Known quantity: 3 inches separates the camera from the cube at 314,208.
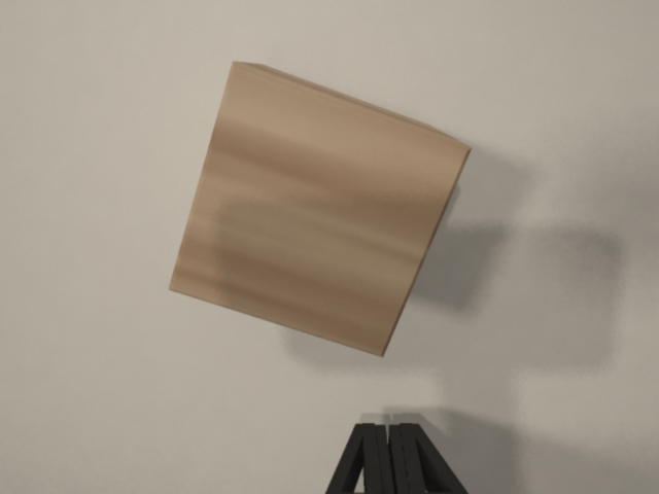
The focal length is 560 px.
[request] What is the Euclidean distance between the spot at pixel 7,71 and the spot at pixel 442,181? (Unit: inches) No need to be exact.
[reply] 3
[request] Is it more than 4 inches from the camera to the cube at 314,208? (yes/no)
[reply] no
